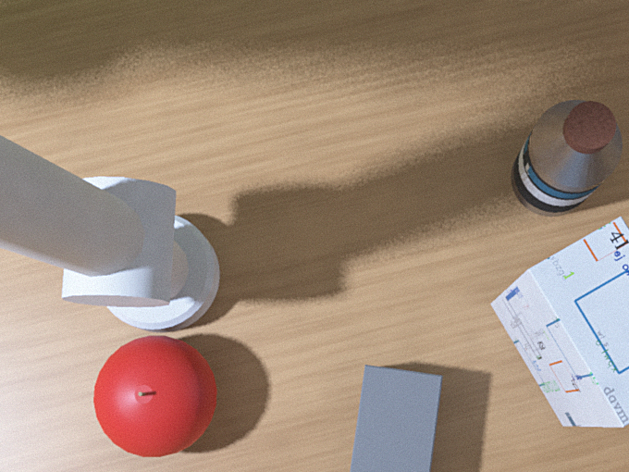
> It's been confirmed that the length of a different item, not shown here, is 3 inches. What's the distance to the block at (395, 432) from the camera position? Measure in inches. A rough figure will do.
26
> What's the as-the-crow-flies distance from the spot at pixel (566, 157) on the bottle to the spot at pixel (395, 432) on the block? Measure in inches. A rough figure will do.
8
